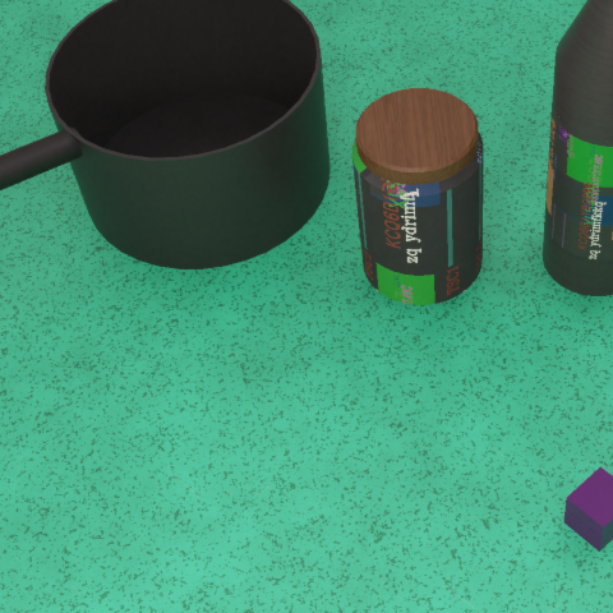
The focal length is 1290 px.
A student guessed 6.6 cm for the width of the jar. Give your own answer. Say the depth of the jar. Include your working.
True size ≈ 8.3 cm
Opposite edges: (356, 196), (482, 196)
Size in the image = 482 - 356 = 126 px
Distance = focal length * true size / size in the image = 1290 * 8.3 / 126 = 85.0 cm
